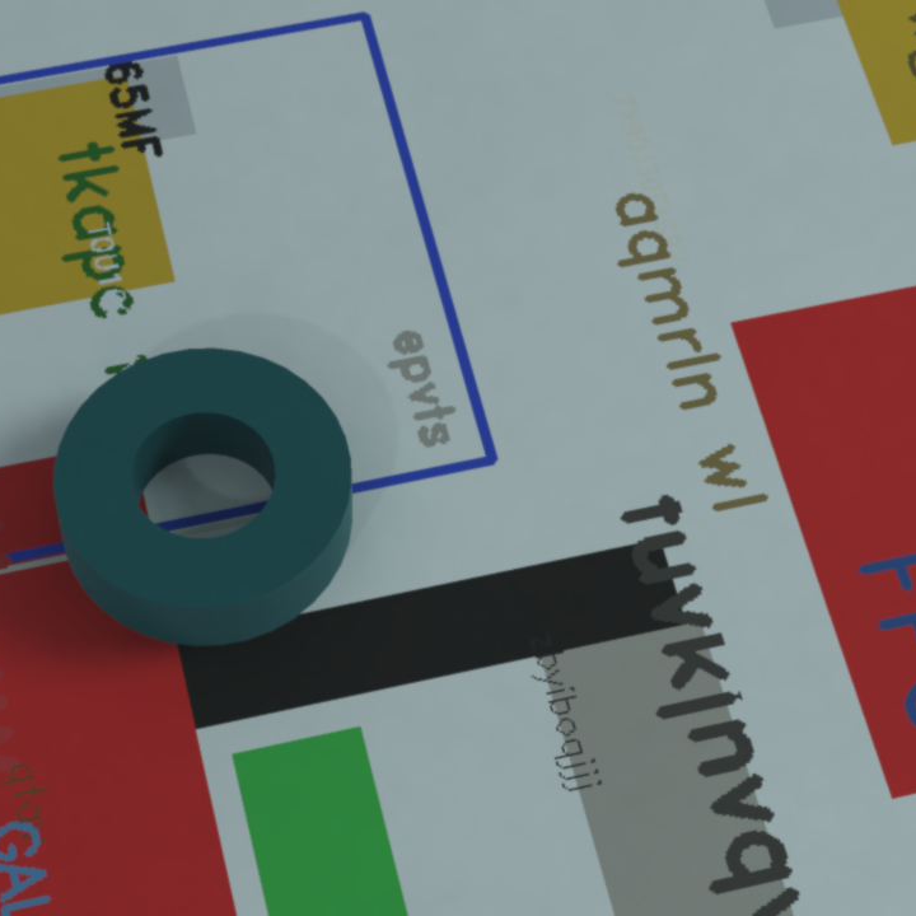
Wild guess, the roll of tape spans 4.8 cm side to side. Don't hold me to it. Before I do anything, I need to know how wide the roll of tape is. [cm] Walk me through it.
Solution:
Depth ≈ 65.8 cm
Edge pixels: (55, 497), (351, 497)
Size in pixels = 351 - 55 = 296 px
Focal length ≈ 2980 px
Actual size = depth · size in pixels / focal length = 65.8 · 296 / 2980 = 6.5 cm
